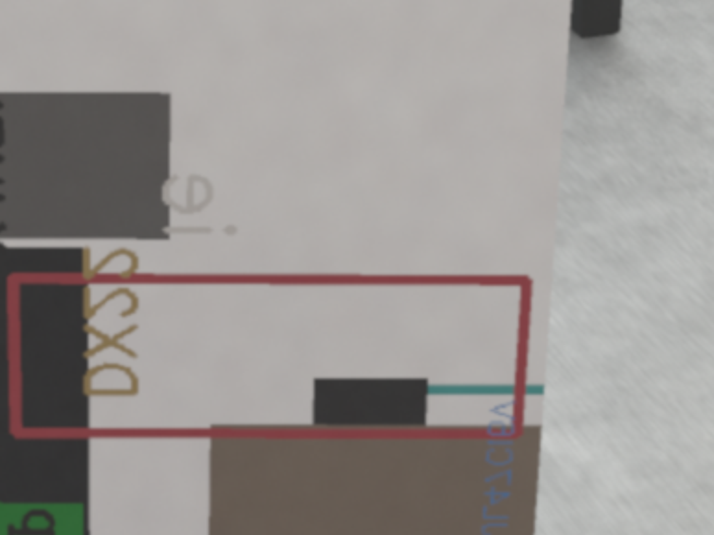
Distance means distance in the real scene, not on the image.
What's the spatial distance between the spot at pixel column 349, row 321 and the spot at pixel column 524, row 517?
Straight line: 2.5 centimetres.
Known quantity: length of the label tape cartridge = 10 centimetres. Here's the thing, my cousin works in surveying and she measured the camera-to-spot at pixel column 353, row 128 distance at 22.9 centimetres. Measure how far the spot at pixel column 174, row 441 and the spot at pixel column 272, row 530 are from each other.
Straight line: 1.2 centimetres.
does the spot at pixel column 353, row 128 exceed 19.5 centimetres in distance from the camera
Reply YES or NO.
YES
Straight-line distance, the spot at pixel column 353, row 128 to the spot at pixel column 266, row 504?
I get 3.5 centimetres.
